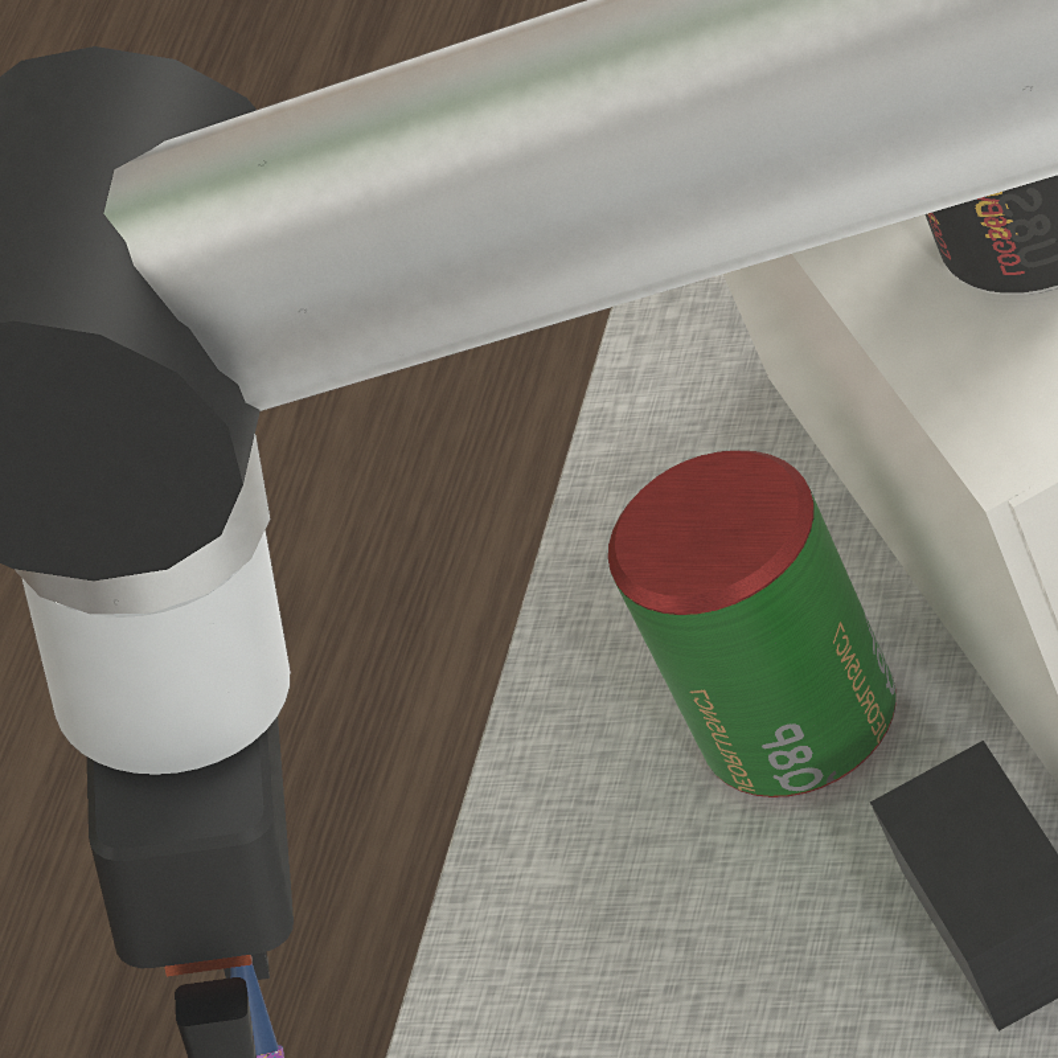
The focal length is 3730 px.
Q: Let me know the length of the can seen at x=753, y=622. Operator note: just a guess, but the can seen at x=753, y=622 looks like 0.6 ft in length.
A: Probably 0.4 ft.
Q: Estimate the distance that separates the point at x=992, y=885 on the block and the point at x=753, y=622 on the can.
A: The distance is about 0.4 ft.
